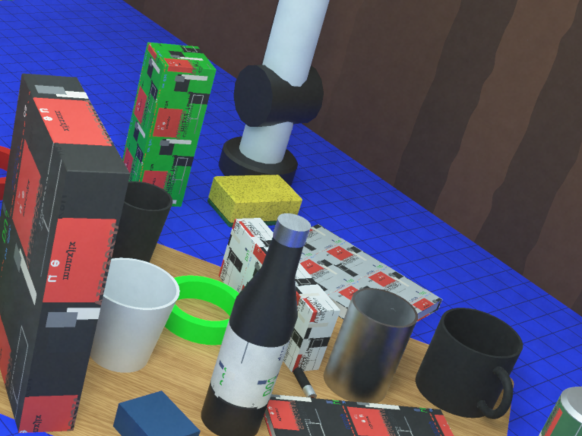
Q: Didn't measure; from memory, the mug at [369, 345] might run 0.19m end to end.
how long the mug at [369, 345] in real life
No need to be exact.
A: 0.12m
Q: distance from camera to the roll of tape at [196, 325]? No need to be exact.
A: 1.17m
